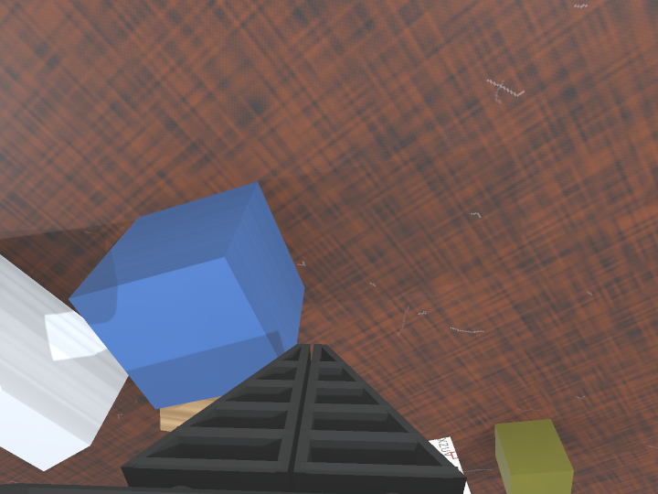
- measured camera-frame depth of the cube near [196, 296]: 5 inches
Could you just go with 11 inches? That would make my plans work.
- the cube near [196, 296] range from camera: 5 inches
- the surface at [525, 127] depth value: 6 inches
